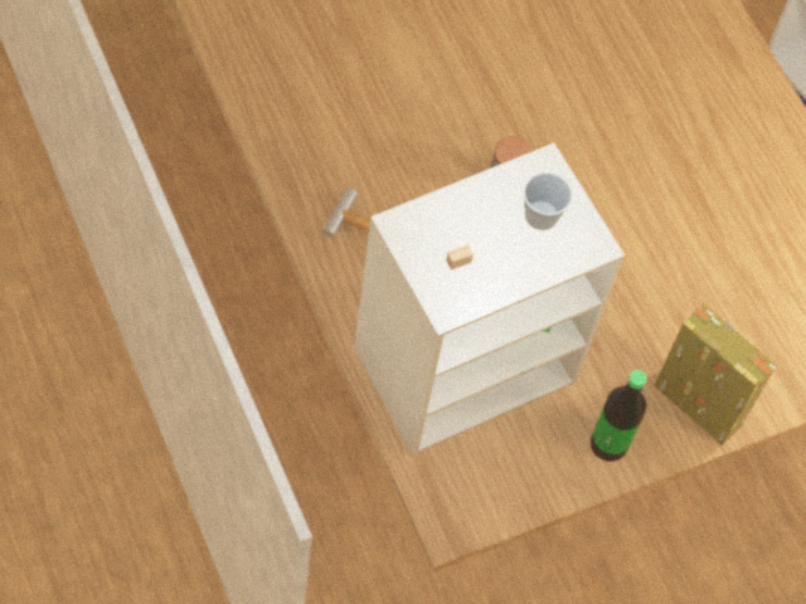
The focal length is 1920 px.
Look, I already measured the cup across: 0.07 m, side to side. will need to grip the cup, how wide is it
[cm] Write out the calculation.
Real size ≈ 7.0 cm (your figure)
So the width is 7.0 cm.
